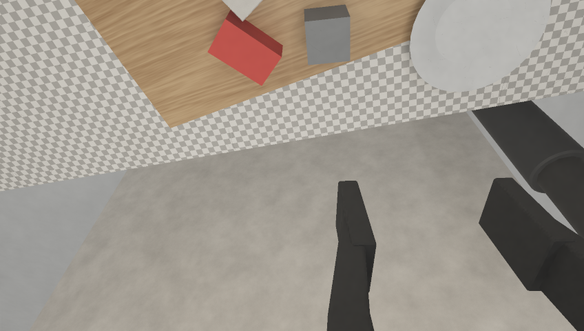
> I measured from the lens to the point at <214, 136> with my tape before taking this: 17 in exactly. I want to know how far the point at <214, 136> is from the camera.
17 in
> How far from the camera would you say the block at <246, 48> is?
12.7 in
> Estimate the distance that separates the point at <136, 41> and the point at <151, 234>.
21.9 in
